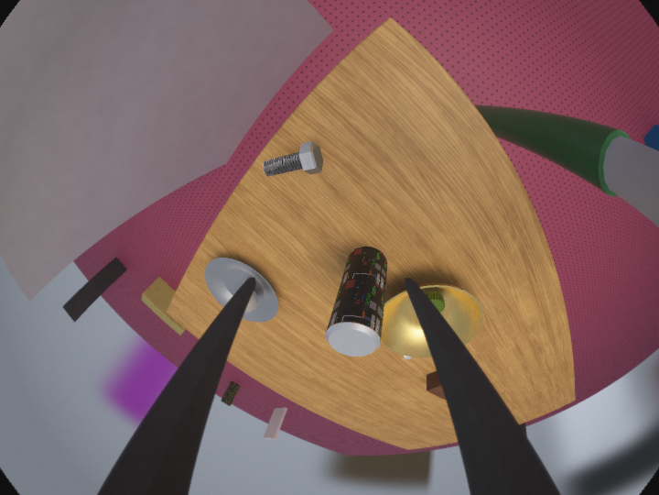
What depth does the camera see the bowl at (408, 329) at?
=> 0.37 m.
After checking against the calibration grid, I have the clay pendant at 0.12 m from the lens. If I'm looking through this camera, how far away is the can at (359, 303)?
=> 0.226 m.
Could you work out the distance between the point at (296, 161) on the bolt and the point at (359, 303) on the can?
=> 0.159 m.
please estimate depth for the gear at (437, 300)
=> 0.312 m.
